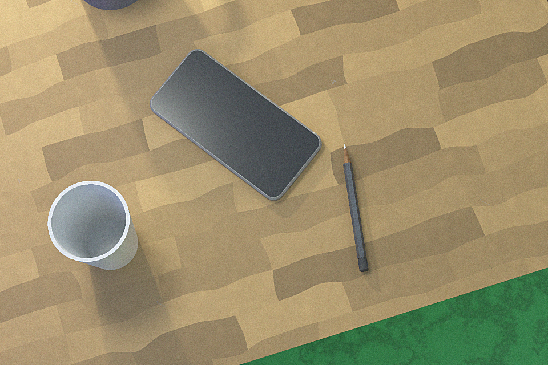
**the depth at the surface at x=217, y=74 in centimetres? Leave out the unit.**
117.6

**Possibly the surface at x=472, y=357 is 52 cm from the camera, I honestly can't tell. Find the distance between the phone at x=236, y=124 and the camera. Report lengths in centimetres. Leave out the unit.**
116.4

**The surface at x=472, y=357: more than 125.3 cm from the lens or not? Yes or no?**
Yes

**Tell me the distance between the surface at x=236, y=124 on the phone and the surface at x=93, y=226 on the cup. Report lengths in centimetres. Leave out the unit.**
15.8

